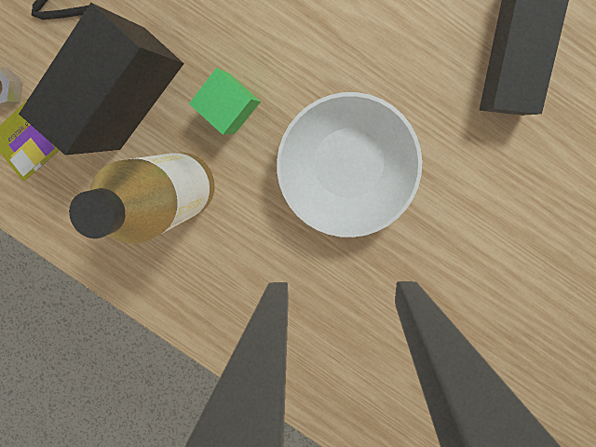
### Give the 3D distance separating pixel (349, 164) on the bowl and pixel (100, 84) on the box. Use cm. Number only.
20.6

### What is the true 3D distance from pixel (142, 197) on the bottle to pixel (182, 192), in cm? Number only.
4.3

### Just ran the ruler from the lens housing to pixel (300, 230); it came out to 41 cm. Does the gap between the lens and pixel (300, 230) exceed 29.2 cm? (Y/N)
Y

